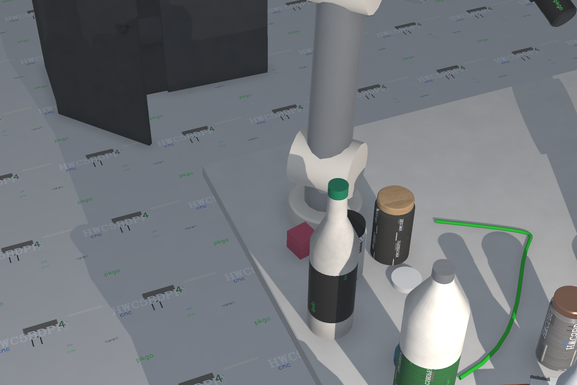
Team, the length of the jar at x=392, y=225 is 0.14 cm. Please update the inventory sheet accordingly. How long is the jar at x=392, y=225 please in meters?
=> That 0.14 cm doesn't fit this picture. I'd estimate 0.14 meters.
